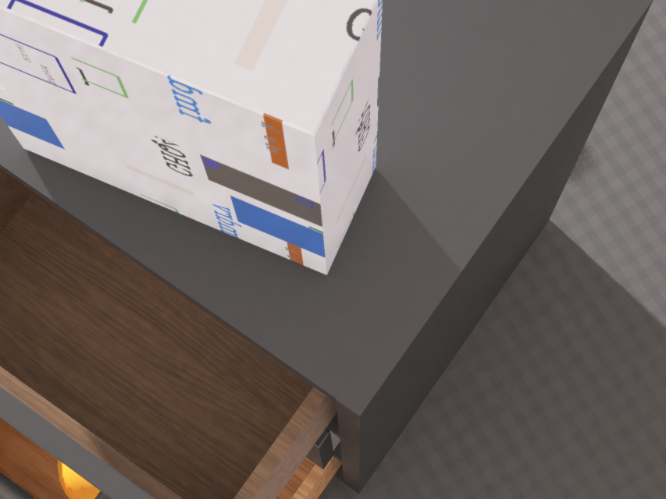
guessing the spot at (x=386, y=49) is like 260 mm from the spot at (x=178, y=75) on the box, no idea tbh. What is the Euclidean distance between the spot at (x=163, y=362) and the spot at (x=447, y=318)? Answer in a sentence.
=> The distance is about 167 mm.
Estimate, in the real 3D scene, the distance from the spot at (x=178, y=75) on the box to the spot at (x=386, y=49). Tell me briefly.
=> Estimated: 237 mm.
